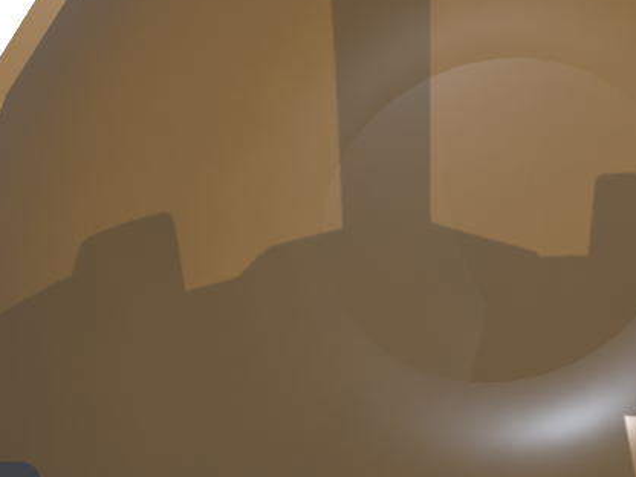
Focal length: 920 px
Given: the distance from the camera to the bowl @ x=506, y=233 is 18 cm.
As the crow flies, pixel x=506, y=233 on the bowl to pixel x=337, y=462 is 6 cm.
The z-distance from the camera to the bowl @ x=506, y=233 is 18 cm.
